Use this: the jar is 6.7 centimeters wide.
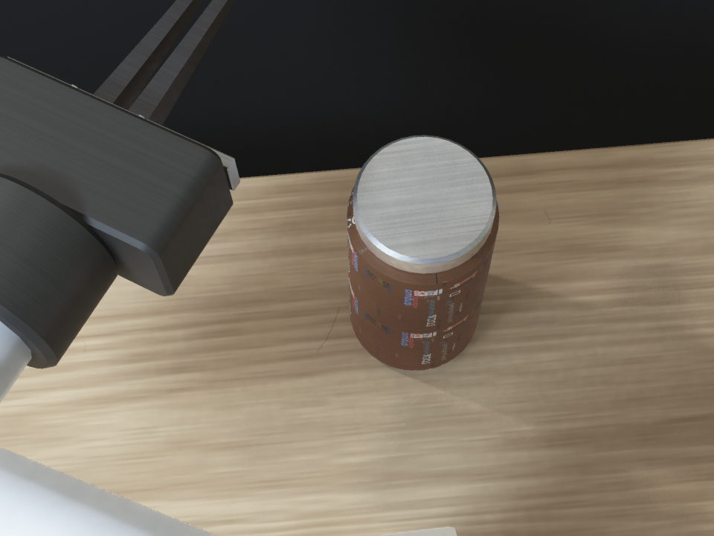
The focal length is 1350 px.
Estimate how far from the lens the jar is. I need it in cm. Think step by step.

Real span = 6.7 cm (as stated)
Edge pixels: (348, 253), (492, 253)
Span in pixels = 492 - 348 = 144 px
Distance = focal length * real span / span in pixels = 1350 * 6.7 / 144 = 62.8 cm
